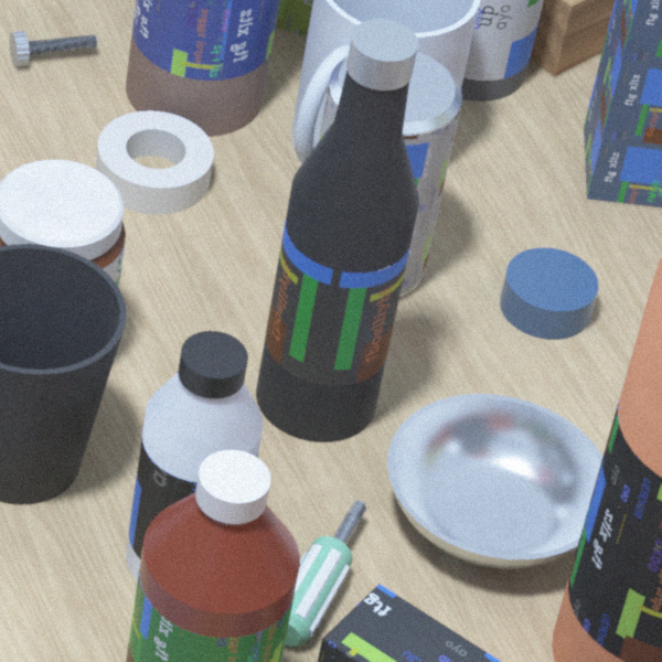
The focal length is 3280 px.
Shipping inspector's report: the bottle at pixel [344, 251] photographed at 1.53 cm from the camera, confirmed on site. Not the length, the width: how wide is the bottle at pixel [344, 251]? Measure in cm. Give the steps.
1.53 cm can't be right, so I'll go by the picture.
Depth ~ 153.1 cm
Edge pixels: (286, 217), (410, 242)
Apparent span = sqrt((410 - 286)**2 + (242 - 217)**2) = 126 px
Real span = depth * apparent span / focal length = 153.1 * 126 / 3280 = 5.9 cm
